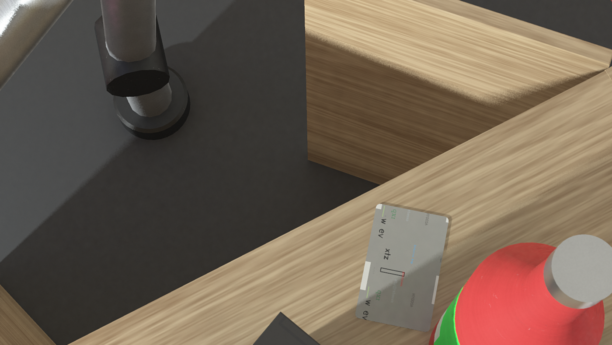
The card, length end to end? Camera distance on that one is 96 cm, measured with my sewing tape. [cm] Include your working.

Distance = 96.0 cm (given)
Endpoints: (391, 325), (414, 210)
Span in the image = √((414 - 391)² + (325 - 210)²) = 117 px
Focal length ≈ 1060 px
Real span = distance × span in the image / focal length = 96.0 × 117 / 1060 = 10.6 cm
